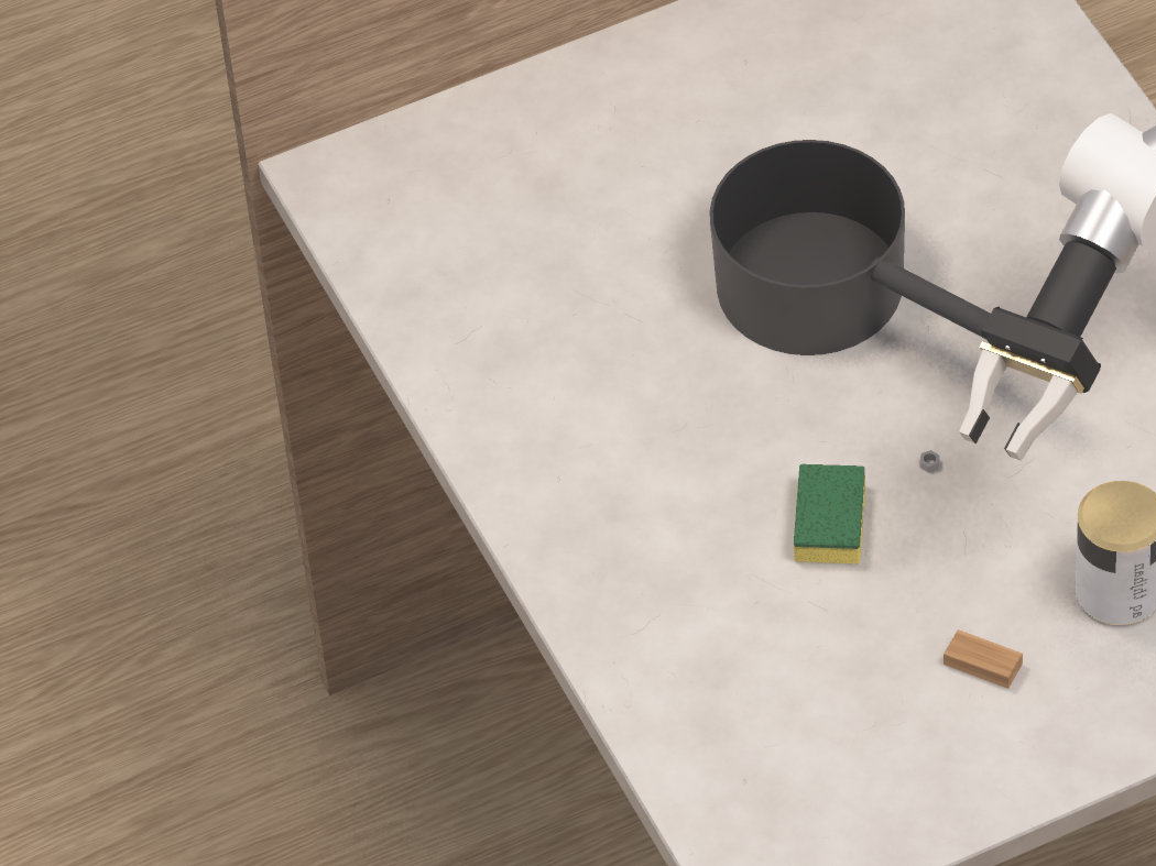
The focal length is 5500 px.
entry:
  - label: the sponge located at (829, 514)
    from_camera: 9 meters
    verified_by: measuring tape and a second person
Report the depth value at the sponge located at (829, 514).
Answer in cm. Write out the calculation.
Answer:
Distance from the camera = 900.0 cm (as stated)
So the depth is 900.0 cm.
